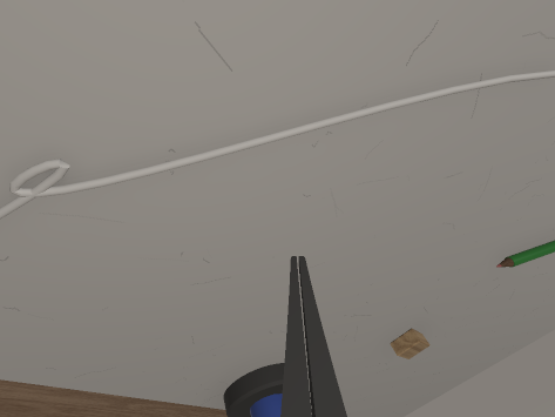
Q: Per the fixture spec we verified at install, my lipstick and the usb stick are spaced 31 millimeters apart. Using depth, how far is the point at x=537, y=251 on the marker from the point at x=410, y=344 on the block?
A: 178 millimeters.
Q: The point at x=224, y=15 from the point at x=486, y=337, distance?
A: 633 millimeters.
